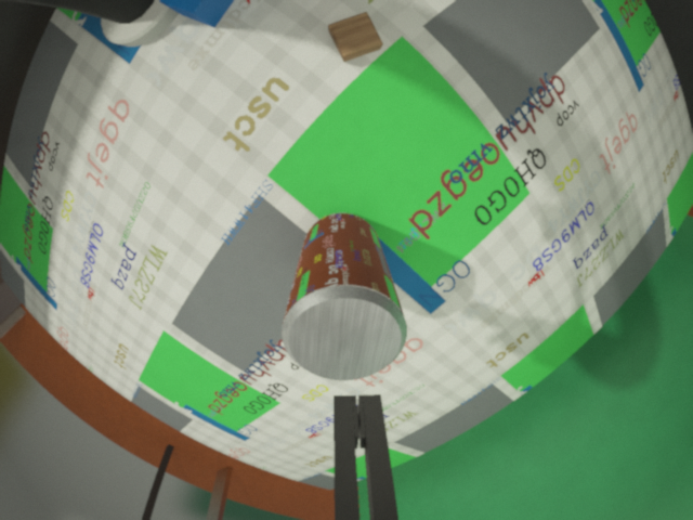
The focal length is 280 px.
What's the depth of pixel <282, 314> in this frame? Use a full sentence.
In camera coordinates, pixel <282, 314> has a depth of 281mm.
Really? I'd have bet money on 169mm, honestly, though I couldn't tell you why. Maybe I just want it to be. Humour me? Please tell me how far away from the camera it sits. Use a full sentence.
The z-distance from the camera to pixel <282, 314> is 281mm.
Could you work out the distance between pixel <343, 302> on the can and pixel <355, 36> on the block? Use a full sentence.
The 3D distance between pixel <343, 302> on the can and pixel <355, 36> on the block comes to 179mm.
